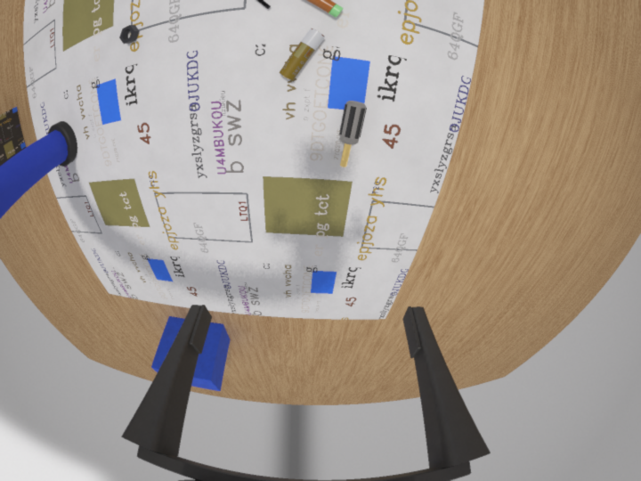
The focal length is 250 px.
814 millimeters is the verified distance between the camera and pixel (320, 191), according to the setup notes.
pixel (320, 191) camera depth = 814 millimeters
